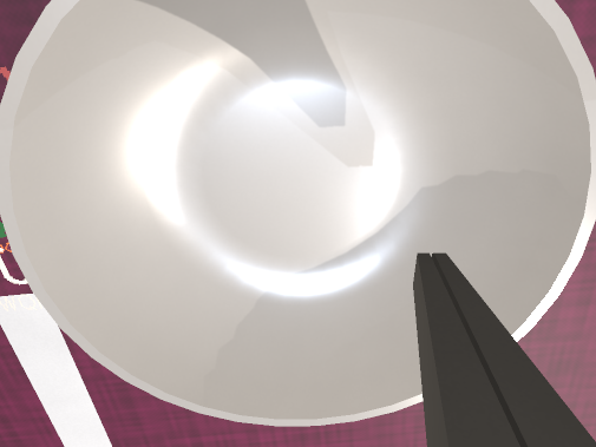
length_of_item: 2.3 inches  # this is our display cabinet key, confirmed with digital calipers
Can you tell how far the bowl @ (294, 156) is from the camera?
Maybe 5 inches.

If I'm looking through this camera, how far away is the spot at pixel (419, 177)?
Close to 5.1 inches.

